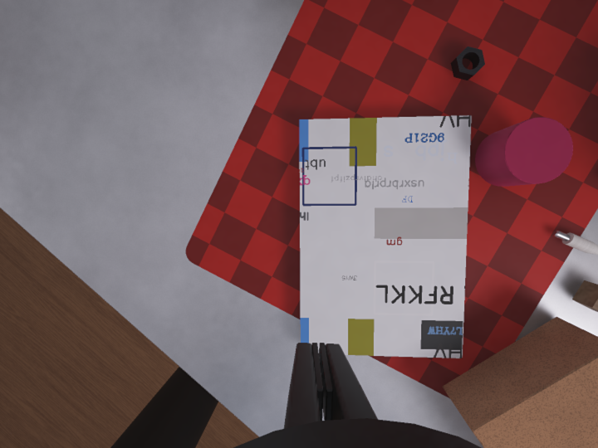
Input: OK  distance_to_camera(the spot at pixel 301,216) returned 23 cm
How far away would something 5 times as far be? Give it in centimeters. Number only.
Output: 115
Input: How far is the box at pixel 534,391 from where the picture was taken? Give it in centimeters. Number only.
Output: 19
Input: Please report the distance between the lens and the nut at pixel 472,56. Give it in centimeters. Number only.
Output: 22
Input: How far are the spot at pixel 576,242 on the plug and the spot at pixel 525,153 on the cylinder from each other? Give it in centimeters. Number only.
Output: 9
